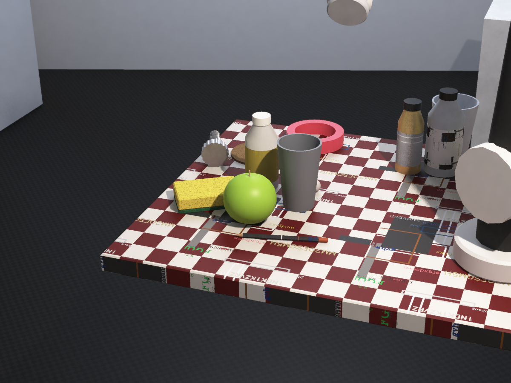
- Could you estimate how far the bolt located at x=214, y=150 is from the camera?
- 1.59 m
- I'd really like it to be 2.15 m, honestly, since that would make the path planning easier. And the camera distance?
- 1.59 m
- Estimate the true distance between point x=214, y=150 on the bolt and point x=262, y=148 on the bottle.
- 0.14 m
